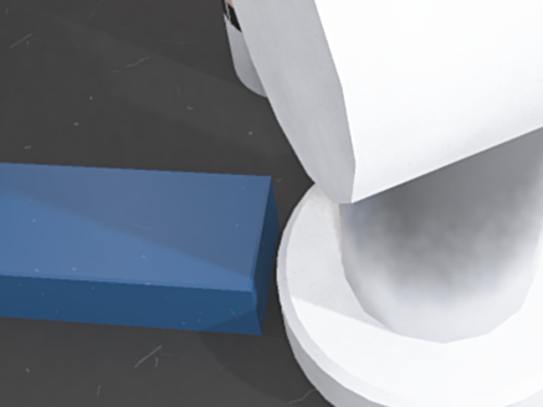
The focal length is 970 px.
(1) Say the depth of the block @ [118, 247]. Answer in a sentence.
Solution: It's 39.1 cm away.
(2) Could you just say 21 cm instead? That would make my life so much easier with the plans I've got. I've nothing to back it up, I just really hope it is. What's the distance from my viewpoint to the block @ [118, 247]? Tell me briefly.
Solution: Close to 39.1 cm.
